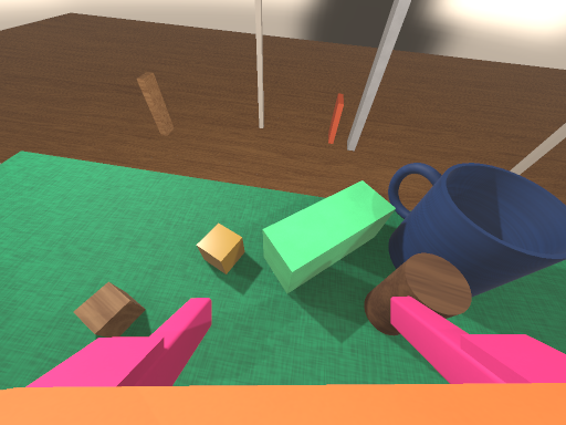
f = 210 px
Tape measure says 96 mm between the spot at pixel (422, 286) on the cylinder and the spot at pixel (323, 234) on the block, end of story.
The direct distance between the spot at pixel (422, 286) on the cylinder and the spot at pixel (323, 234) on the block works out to 96 mm.
